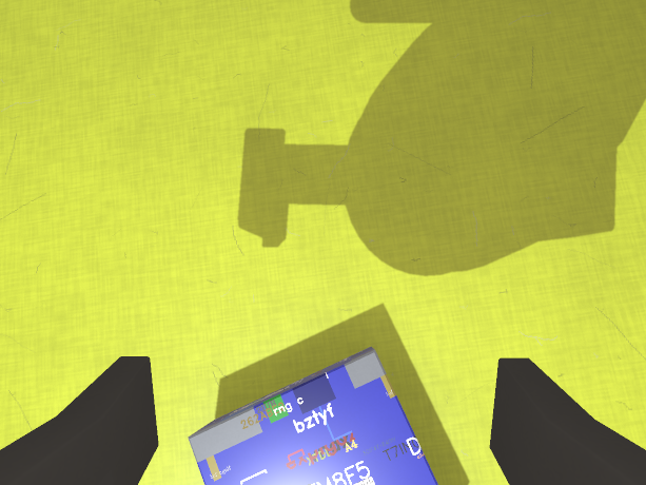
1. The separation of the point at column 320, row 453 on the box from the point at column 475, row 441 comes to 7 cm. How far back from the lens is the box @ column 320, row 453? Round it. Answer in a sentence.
Along the camera's viewing axis, the box @ column 320, row 453 is 16 cm out.
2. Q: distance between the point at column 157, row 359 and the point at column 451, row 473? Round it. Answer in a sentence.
The distance from the point at column 157, row 359 to the point at column 451, row 473 is 13 cm.
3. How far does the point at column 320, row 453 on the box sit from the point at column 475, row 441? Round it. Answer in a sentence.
The Euclidean distance from the point at column 320, row 453 on the box to the point at column 475, row 441 measures 7 cm.
